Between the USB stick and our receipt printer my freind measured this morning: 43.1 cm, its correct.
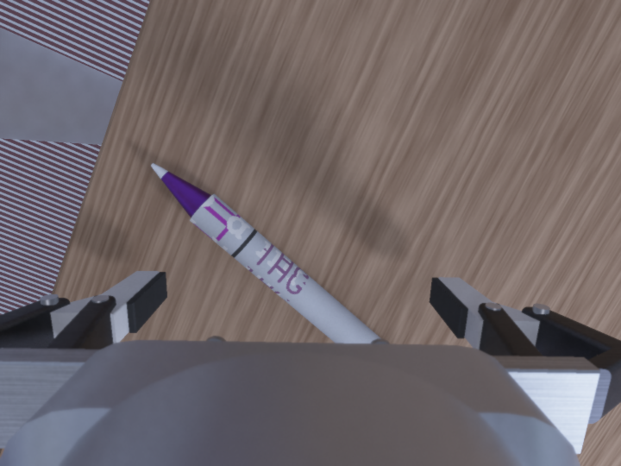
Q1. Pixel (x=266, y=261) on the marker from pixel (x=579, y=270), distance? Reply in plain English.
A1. It's about 13.8 cm.

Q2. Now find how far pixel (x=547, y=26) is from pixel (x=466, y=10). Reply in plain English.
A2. It's about 3.3 cm.

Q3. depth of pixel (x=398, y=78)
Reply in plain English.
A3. Roughly 14.7 cm from the viewpoint.

